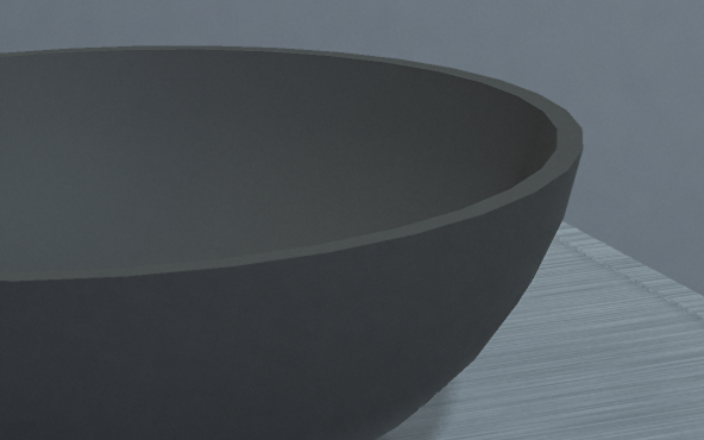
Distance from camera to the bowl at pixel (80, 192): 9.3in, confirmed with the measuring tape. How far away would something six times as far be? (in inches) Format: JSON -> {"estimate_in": 55.8}
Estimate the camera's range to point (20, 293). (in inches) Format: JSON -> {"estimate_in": 6.1}
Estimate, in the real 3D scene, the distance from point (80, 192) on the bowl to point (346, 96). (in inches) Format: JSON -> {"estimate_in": 1.2}
